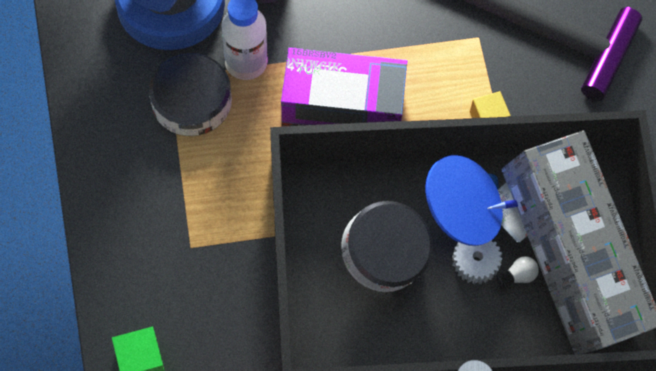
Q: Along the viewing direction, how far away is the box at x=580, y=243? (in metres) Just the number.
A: 1.28
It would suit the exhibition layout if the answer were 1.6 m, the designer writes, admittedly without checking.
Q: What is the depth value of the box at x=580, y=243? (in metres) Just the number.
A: 1.28
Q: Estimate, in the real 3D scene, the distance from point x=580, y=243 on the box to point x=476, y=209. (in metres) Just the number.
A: 0.12
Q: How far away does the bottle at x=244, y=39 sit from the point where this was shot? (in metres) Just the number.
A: 1.39
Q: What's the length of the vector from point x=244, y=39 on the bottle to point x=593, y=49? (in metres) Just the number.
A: 0.38
